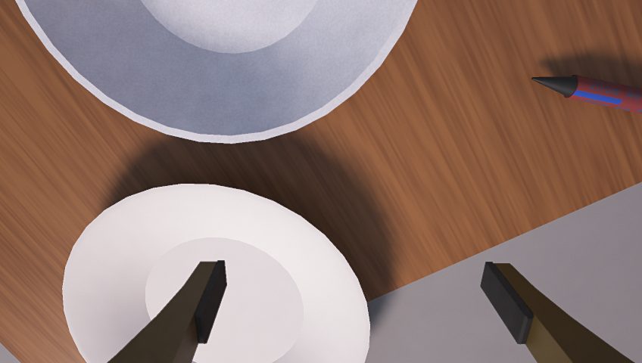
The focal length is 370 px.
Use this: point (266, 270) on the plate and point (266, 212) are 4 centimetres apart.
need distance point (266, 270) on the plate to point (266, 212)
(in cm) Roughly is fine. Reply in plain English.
Straight line: 4 centimetres.
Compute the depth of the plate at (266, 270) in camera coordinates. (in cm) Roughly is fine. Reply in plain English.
The camera is 19 centimetres from the plate at (266, 270).
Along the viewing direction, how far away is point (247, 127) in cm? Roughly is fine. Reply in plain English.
Depth: 14 centimetres.
